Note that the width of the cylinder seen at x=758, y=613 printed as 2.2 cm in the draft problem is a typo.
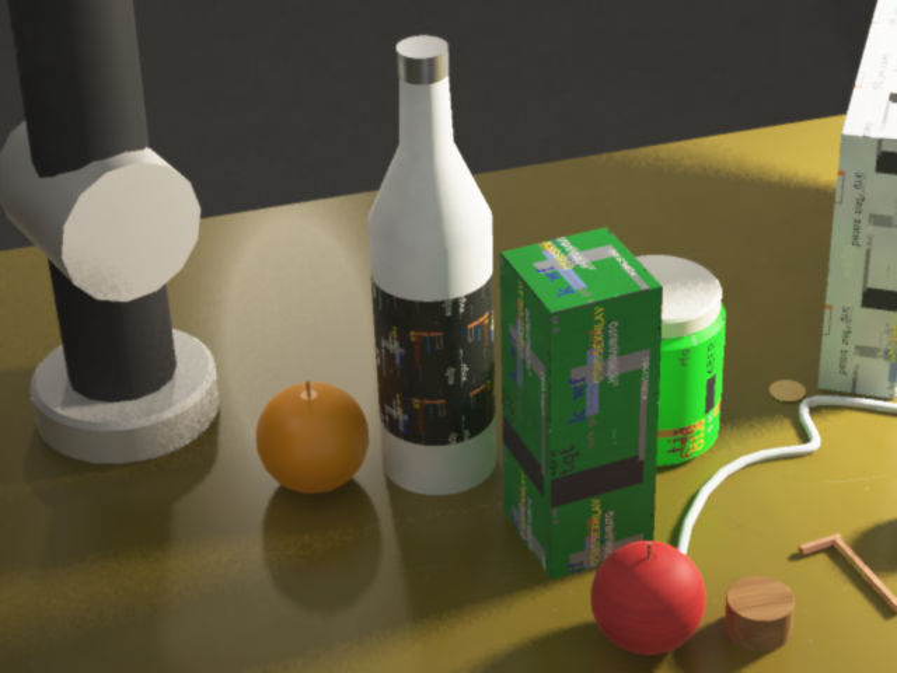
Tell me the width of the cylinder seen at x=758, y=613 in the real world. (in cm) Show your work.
Depth ≈ 111.6 cm
Endpoints: (726, 611), (792, 616)
Apparent size = sqrt((792 - 726)^2 + (616 - 611)^2) = 66 px
Focal length ≈ 1920 px
Real size = depth * apparent size / focal length = 111.6 * 66 / 1920 = 3.8 cm
